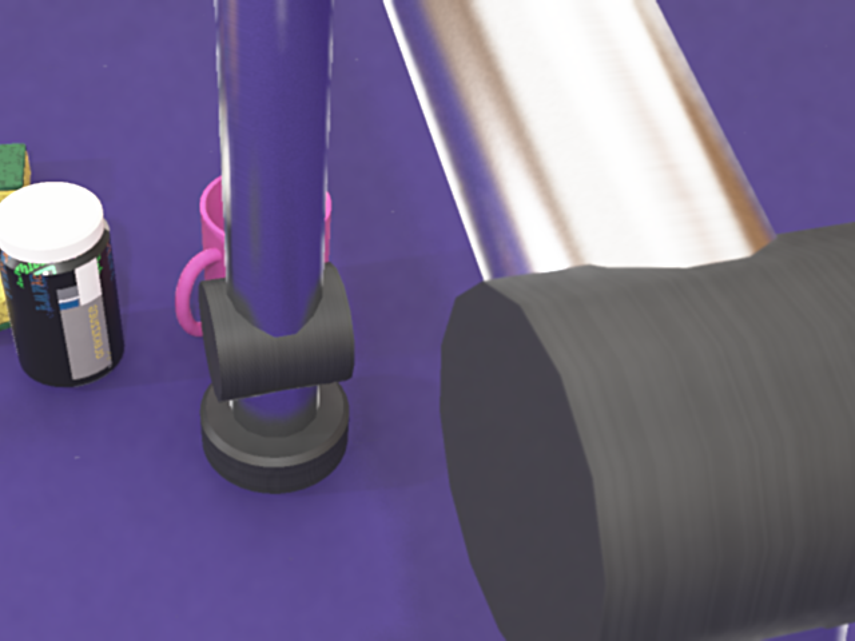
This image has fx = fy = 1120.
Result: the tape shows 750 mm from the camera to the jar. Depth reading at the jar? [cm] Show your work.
Depth ≈ 75.0 cm (given)
Answer: 75.0 cm
